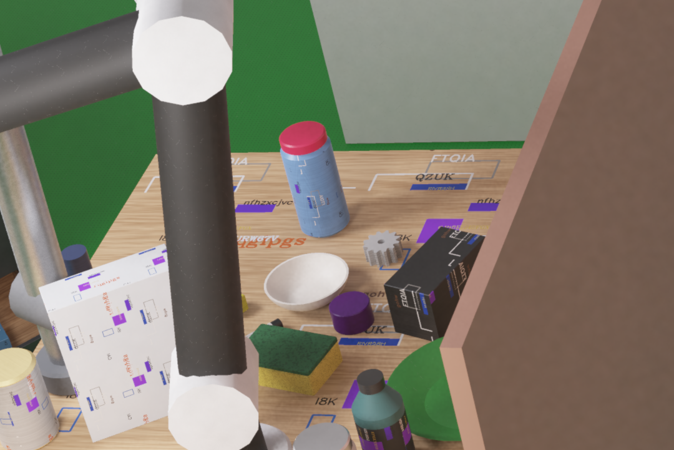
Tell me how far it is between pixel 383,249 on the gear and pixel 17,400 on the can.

0.51 metres

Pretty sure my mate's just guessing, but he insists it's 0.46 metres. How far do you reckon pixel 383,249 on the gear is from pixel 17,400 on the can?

0.51 metres

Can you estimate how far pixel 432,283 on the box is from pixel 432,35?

1.95 metres

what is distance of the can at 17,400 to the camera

2.83 metres

